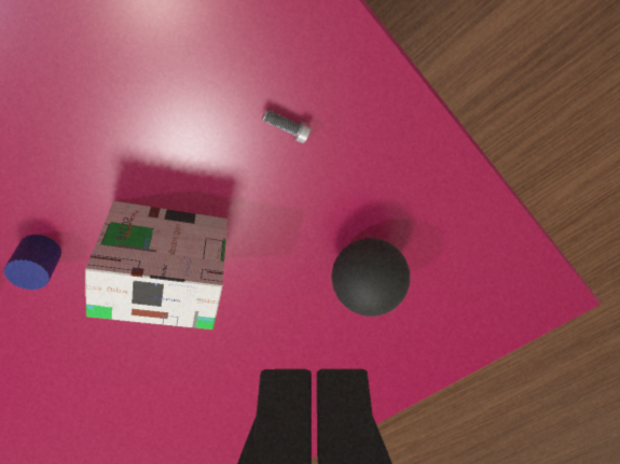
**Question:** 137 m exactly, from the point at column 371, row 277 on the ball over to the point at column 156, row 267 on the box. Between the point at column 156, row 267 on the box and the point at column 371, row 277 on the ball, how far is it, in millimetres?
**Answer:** 137 m can't be right. It looks like about 137 millimeters.

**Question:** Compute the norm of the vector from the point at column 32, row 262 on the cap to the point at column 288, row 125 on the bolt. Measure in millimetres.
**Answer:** 190 millimeters.

